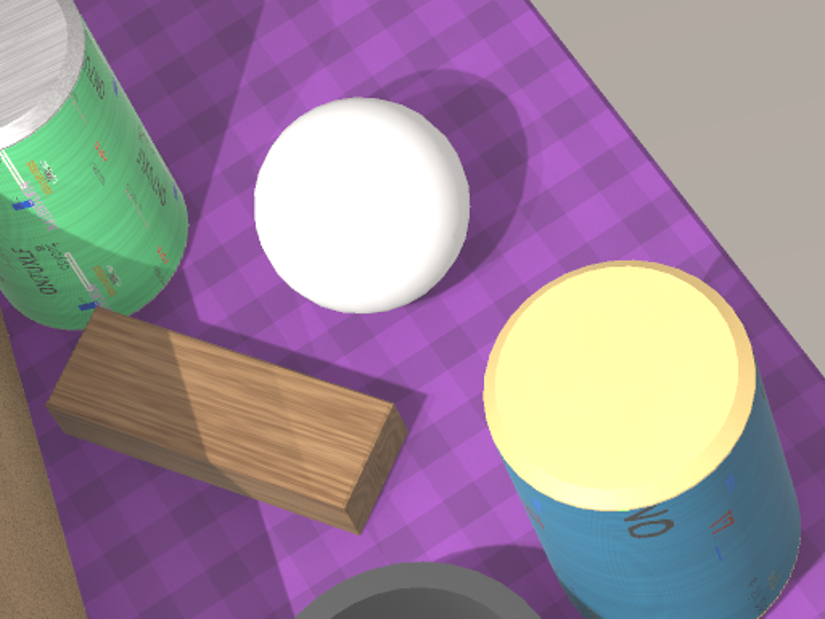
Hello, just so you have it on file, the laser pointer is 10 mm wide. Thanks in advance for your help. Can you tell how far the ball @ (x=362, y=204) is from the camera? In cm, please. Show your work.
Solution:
Physical size ≈ 6.5 cm
Opposite edges: (254, 205), (468, 205)
Size in the image = 468 - 254 = 214 px
Focal length ≈ 3350 px
Distance = focal length · physical size / size in the image = 3350 · 6.5 / 214 = 101.8 cm
